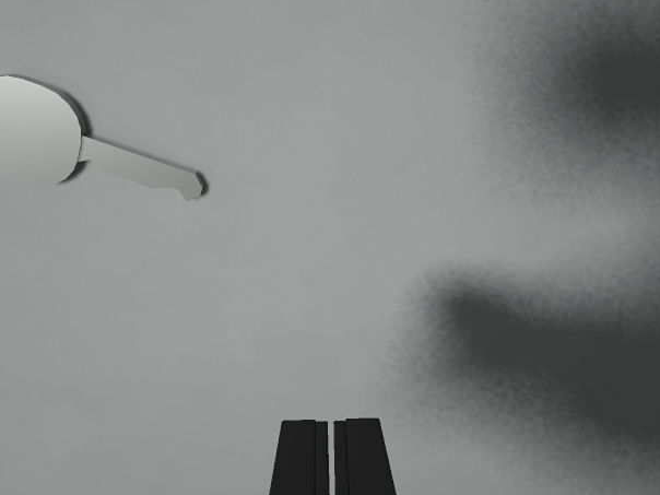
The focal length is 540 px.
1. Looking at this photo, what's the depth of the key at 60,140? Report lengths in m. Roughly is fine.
0.14 m
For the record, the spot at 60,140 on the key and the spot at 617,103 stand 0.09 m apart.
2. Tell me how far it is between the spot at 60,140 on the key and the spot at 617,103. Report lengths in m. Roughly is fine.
0.09 m
